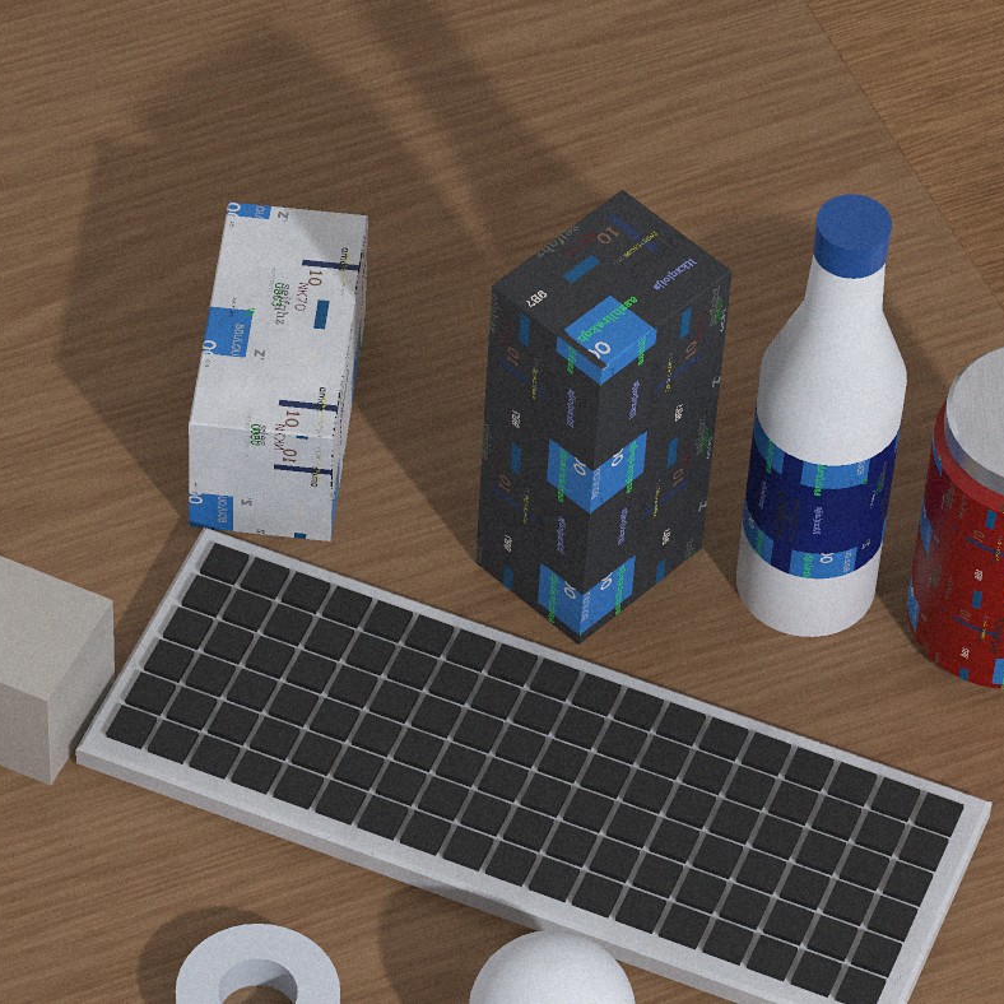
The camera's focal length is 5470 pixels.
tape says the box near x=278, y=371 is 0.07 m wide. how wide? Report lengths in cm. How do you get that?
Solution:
Actual size ≈ 7.0 cm (from the question)
No estimate is needed, so the answer is 7.0 cm.
